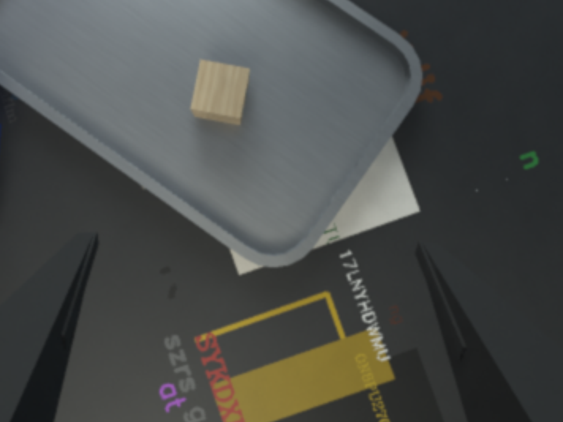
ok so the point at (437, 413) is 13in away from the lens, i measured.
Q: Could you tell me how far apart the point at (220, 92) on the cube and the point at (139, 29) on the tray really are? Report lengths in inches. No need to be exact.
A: 3in
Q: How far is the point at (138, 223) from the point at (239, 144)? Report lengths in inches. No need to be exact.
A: 3in
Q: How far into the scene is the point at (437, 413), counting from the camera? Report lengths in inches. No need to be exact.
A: 13in
